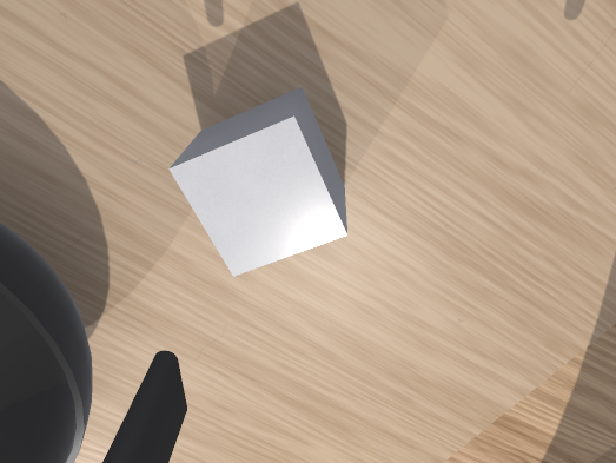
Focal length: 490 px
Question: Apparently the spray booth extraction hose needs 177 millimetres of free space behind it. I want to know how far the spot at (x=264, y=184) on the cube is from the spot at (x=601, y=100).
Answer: About 139 millimetres

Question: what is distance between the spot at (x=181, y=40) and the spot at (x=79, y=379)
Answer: About 135 millimetres

